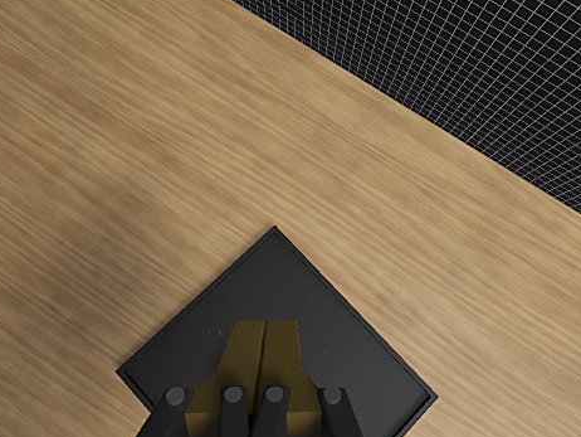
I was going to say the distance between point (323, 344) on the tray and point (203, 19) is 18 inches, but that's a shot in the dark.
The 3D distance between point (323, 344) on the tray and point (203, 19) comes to 13 inches.
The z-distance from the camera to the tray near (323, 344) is 16 inches.
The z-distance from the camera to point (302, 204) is 17 inches.
